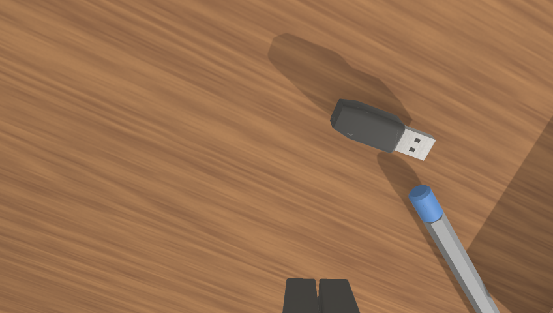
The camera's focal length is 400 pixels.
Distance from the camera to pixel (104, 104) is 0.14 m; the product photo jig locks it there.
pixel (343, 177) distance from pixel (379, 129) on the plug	0.029 m
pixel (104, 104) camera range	0.14 m
